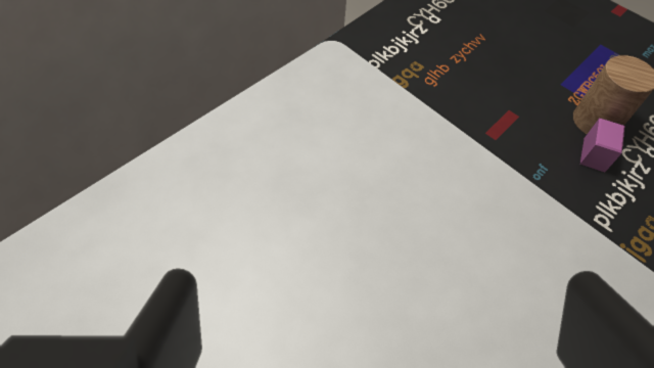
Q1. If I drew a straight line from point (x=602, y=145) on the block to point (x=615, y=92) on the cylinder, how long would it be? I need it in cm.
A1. around 4.5 centimeters

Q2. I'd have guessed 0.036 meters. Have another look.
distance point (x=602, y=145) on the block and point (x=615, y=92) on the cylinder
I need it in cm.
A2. around 4.5 centimeters

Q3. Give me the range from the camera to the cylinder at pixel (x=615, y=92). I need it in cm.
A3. around 41.5 centimeters

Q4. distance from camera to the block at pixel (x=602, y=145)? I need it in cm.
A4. around 41.5 centimeters

